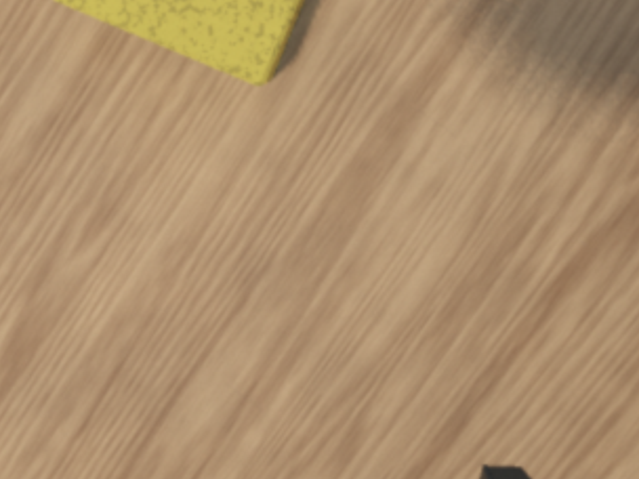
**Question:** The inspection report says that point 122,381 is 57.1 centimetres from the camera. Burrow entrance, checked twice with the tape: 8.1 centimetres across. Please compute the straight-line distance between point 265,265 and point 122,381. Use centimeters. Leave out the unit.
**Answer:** 11.5

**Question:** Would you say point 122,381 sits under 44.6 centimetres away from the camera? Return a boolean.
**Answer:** False

